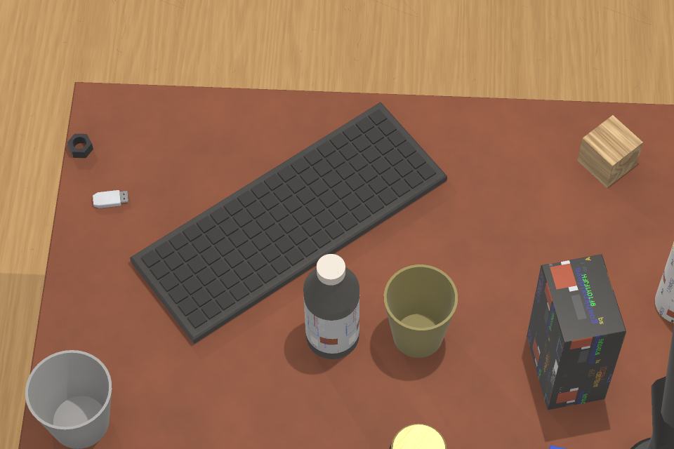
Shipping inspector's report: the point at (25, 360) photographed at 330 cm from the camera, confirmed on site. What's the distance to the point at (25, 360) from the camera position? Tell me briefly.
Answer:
330 cm, going by the figure you gave.
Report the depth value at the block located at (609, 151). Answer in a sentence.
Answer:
The camera is 253 cm from the block located at (609, 151).
